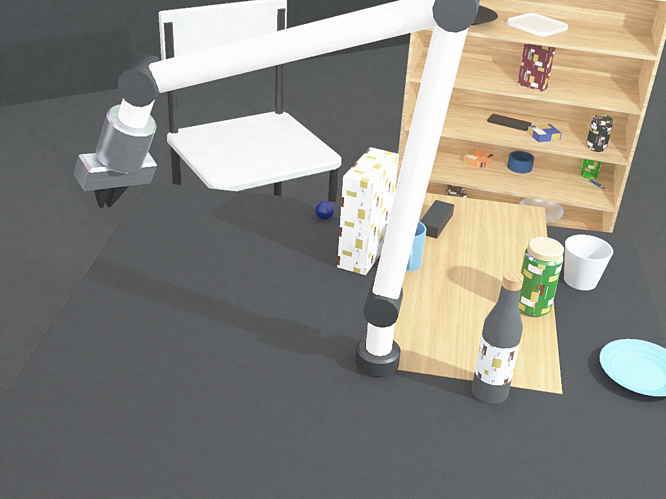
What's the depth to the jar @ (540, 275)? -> approx. 1.503 meters
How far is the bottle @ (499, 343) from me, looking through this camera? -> approx. 1.29 meters
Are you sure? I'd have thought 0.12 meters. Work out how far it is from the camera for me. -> approx. 1.29 meters
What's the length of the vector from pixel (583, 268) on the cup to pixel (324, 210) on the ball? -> approx. 0.541 meters
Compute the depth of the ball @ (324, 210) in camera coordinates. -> approx. 1.79 meters
